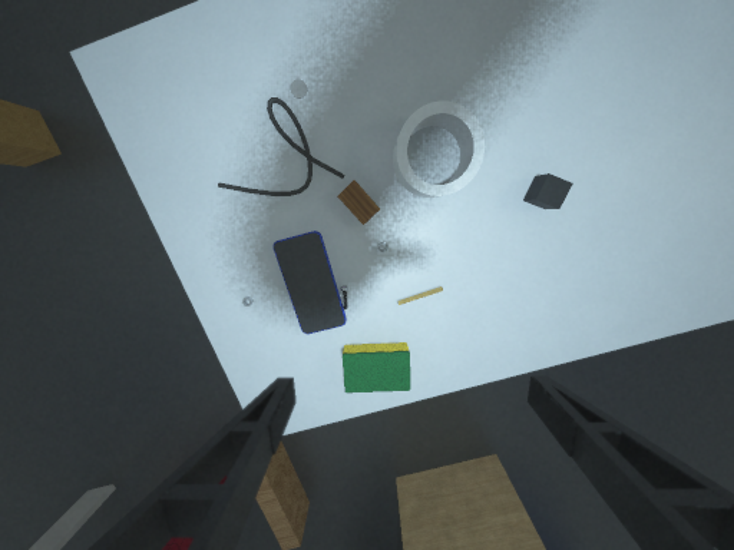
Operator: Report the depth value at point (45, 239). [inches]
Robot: I'd estimate 48.3 inches.
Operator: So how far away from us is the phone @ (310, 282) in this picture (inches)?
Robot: It's roughly 15.3 inches from the lens.
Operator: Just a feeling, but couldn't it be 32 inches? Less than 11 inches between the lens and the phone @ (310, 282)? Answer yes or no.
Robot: no
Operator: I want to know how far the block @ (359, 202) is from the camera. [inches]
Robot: Maybe 13.9 inches.
